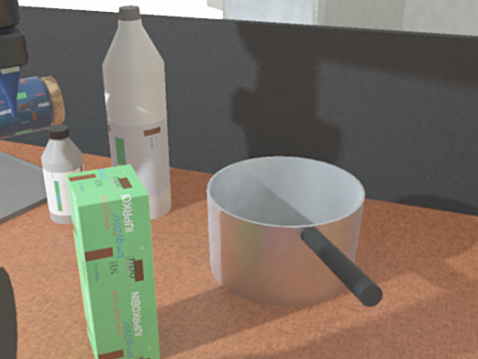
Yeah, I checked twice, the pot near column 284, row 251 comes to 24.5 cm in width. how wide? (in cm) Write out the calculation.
Real size = 24.5 cm (as stated)
Answer: 24.5 cm
